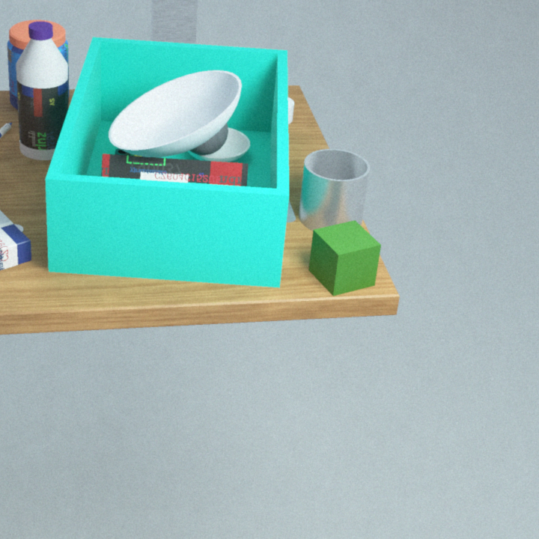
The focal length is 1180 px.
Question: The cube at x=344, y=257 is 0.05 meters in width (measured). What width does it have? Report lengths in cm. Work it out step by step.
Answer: Actual size: about 5.0 cm (as stated)
There's nothing to calculate: the width is 5.0 cm.
